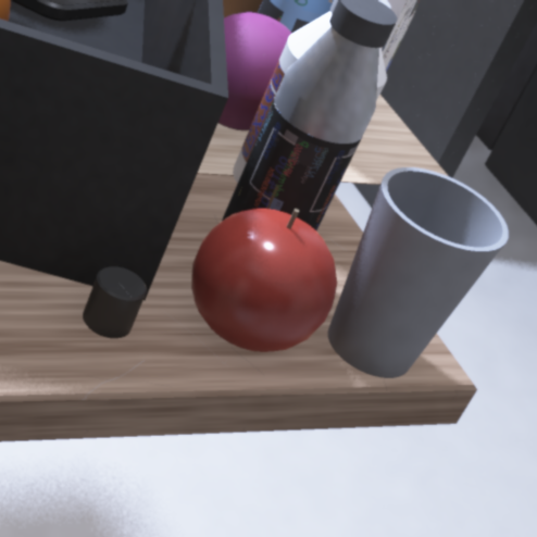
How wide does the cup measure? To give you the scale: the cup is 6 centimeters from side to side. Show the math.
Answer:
True span = 6.0 cm (your figure)
Answer: 6.0 cm
